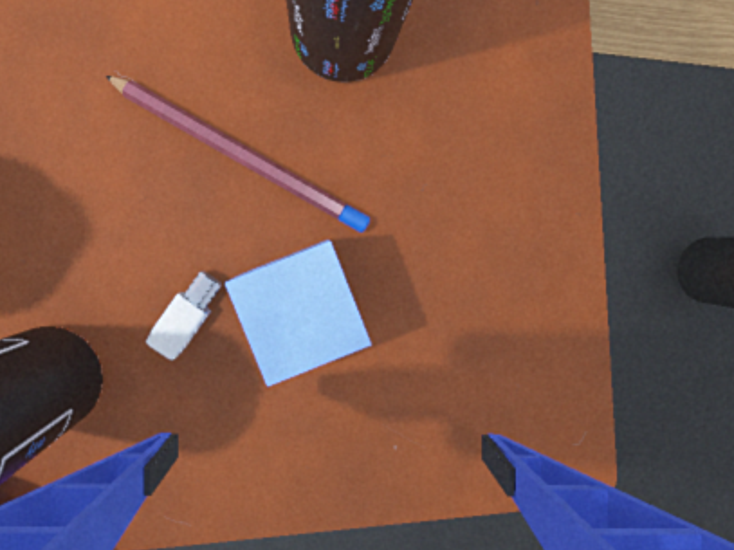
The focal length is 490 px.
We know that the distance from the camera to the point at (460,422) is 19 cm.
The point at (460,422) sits 19 cm from the camera.
